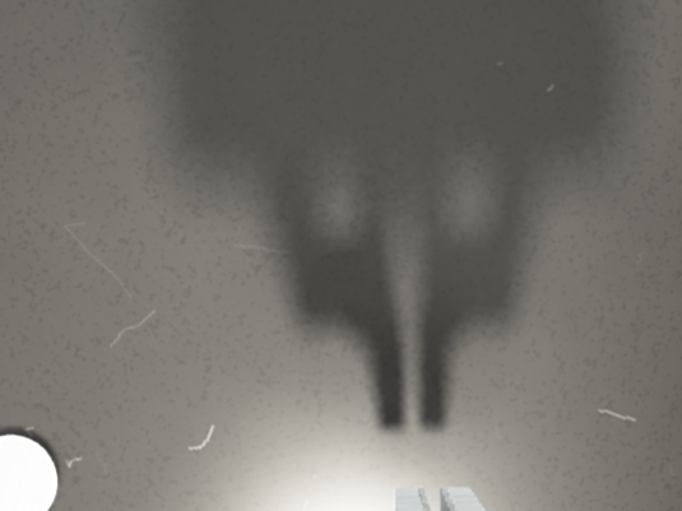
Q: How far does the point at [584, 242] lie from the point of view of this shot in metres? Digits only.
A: 0.153
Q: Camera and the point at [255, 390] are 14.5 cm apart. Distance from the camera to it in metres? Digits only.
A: 0.145
